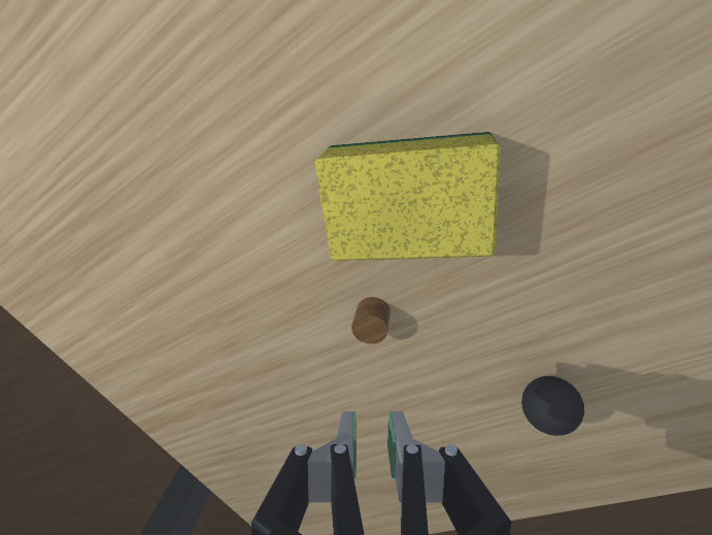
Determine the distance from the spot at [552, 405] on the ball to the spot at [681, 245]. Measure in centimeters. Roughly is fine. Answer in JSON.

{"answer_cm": 13}

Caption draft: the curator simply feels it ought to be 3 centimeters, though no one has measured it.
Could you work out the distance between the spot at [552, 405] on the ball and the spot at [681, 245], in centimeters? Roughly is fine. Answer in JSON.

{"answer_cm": 13}

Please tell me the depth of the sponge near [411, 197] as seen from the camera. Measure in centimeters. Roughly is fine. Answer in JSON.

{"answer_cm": 23}

